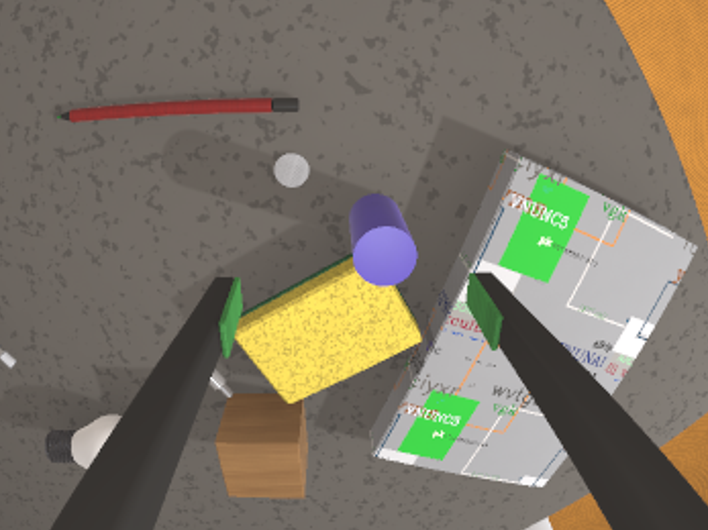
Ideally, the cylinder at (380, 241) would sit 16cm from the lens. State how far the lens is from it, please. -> 21.4cm
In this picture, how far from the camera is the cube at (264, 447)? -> 26.7cm
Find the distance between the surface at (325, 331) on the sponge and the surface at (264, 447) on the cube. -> 7.8cm
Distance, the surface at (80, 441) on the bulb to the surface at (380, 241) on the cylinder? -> 24.9cm
